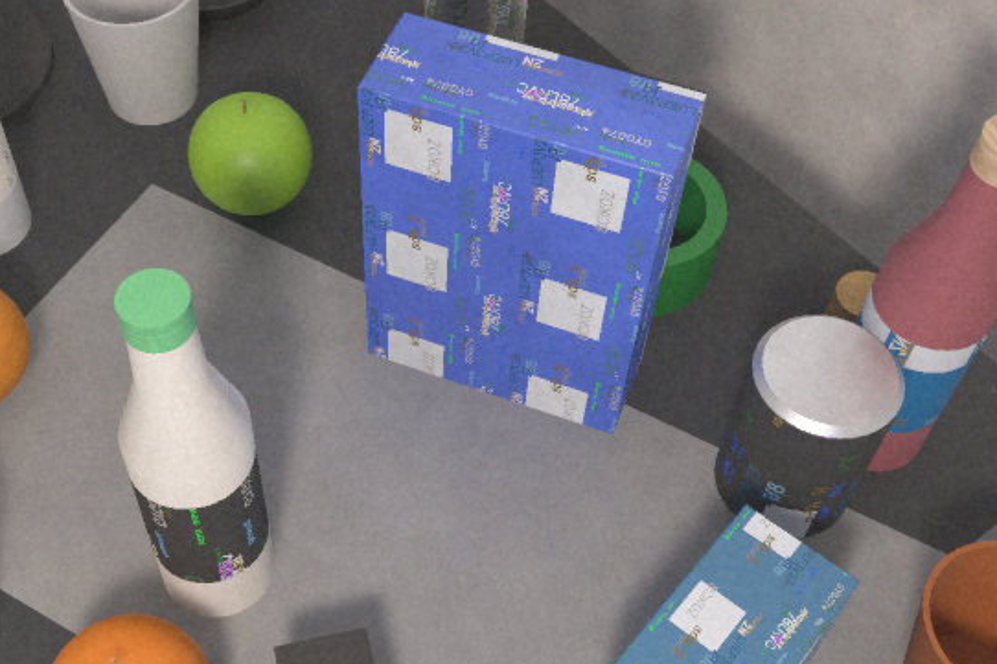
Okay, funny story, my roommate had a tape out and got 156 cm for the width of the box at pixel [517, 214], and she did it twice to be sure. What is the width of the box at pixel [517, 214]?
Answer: That 156 cm doesn't fit this picture. I'd estimate 156 millimetres.
